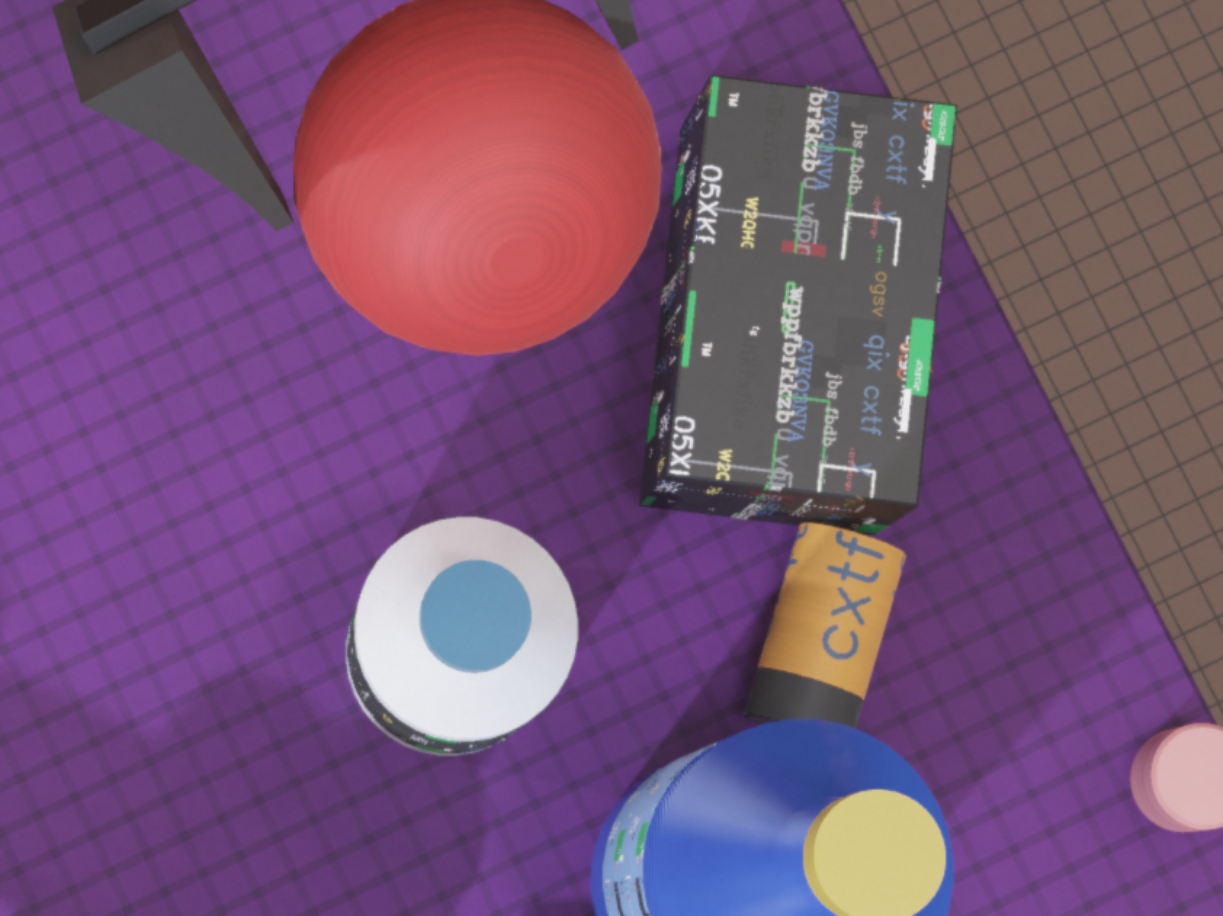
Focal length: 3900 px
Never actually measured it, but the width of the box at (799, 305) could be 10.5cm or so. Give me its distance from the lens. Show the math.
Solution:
Physical size ≈ 8.5 cm
Opposite edges: (662, 290), (936, 320)
Apparent size = √((936 - 662)² + (320 - 290)²) = 276 px
Distance from the camera = focal length × physical size / apparent size = 3900 × 8.5 / 276 = 120.1 cm
